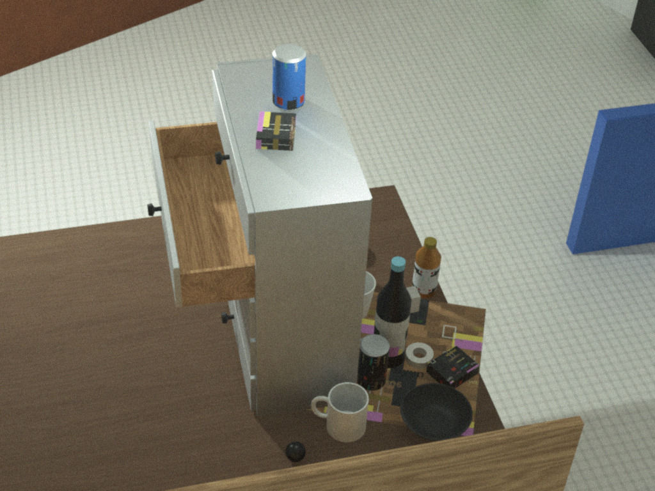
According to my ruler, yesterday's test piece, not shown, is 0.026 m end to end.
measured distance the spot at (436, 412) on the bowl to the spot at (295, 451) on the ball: 0.34 m
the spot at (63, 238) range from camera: 2.83 m
